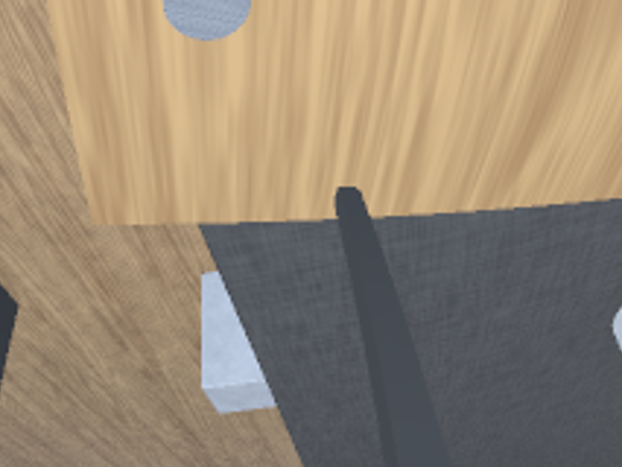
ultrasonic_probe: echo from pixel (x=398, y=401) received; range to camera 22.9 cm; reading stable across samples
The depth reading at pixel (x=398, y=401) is 22.9 cm.
